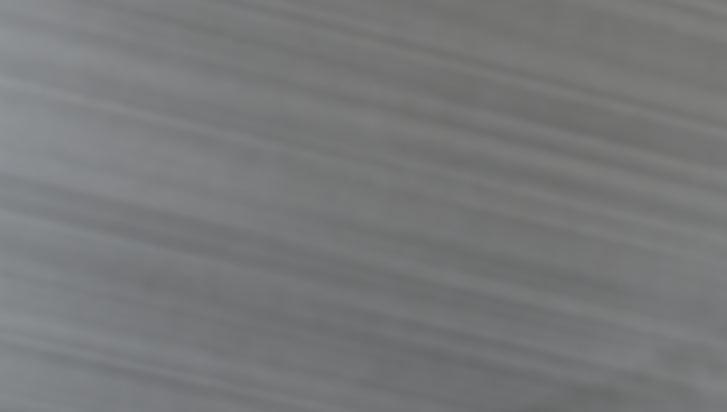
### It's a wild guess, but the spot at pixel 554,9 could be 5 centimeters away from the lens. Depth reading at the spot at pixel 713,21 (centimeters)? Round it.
Approx. 12 centimeters.

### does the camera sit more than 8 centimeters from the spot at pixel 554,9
Yes.

